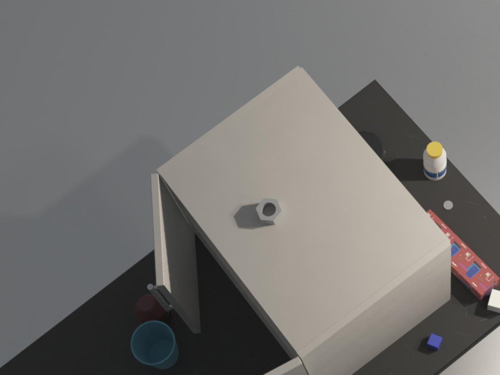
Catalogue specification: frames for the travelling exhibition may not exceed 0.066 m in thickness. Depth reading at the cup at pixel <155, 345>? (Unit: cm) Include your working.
Physical span ≈ 9.1 cm
Opposite edges: (132, 335), (178, 351)
Apparent span = sqrt((178 - 132)^2 + (351 - 335)^2) = 49 px
Focal length ≈ 1280 px
Depth = focal length * physical span / apparent span = 1280 * 9.1 / 49 = 237.7 cm
